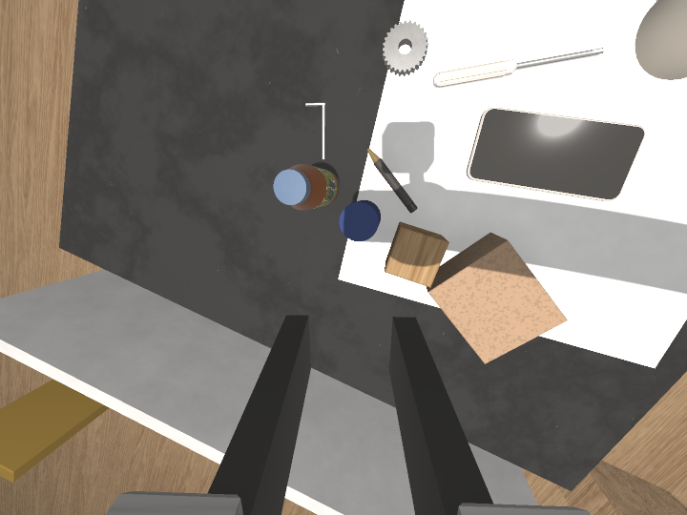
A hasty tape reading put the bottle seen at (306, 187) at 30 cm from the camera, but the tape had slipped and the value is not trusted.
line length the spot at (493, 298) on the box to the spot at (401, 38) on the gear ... 28.2 cm.
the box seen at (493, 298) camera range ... 28.6 cm.
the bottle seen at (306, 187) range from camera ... 23.7 cm.
